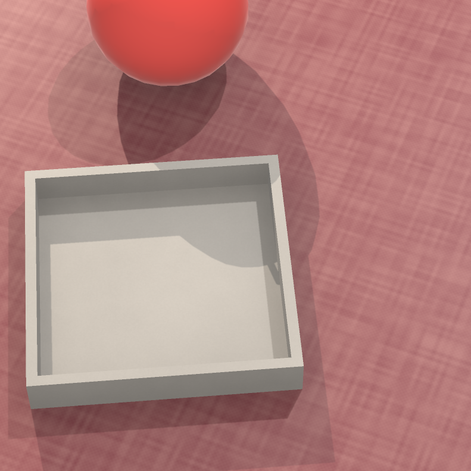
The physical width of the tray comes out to 10.2 cm.
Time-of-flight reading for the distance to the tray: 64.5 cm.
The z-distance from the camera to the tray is 64.5 cm.
